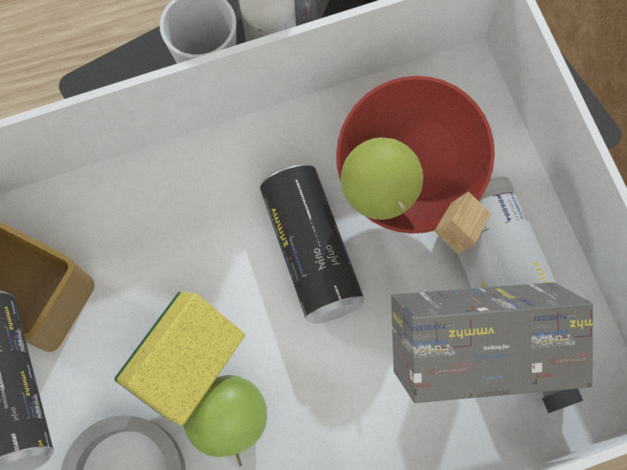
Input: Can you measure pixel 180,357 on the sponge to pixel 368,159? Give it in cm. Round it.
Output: 21
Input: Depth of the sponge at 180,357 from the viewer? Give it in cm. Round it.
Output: 64
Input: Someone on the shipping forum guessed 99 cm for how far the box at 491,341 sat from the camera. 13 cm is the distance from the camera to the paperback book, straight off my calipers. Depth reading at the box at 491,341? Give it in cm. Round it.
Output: 59
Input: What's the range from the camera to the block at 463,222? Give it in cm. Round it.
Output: 64
